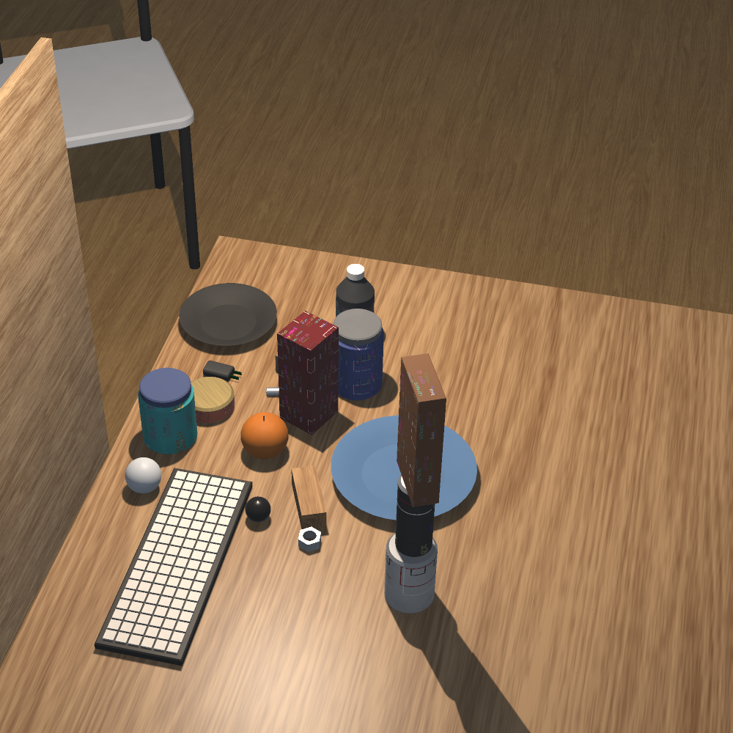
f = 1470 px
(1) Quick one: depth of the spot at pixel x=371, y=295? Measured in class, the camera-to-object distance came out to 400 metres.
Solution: About 2.52 metres, going by the photo. Is 400 metres a typo?
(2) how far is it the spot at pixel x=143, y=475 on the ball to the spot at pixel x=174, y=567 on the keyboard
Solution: 0.17 metres
